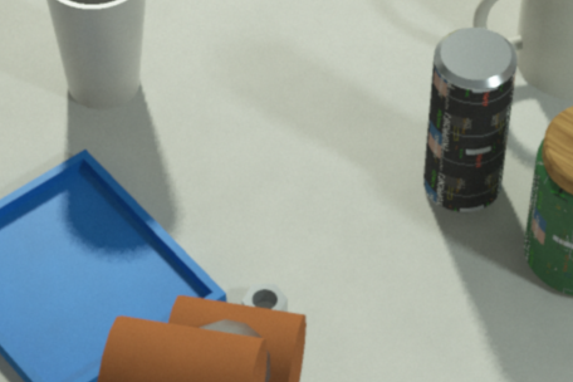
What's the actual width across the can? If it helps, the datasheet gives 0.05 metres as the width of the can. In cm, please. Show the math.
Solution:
Real size: about 5.0 cm, as given
Answer: 5.0 cm
